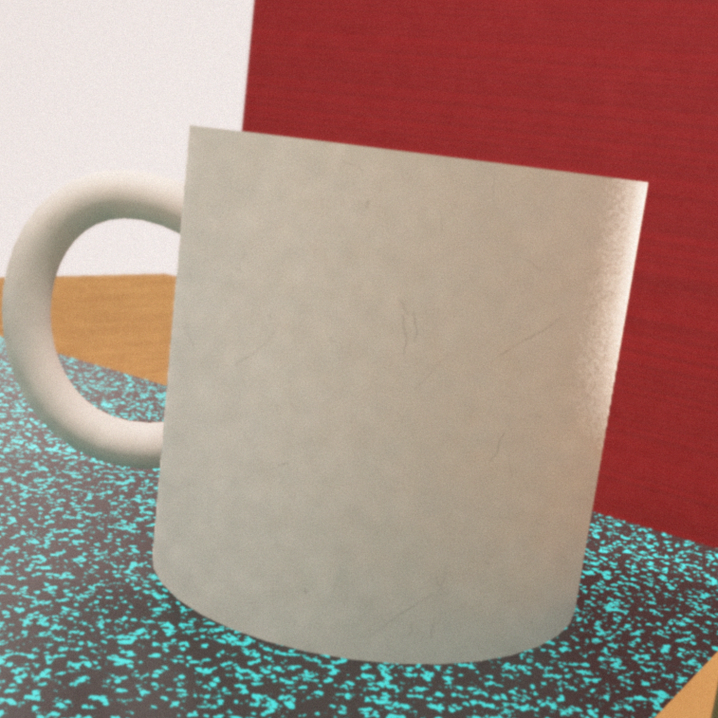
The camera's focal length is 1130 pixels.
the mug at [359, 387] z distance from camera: 191 mm
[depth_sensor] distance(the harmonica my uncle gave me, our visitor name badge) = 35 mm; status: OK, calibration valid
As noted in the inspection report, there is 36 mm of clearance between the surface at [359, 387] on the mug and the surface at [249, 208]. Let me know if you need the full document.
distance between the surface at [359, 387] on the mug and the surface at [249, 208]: 36 mm
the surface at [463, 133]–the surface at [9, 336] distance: 430 mm
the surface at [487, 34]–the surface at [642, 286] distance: 162 mm
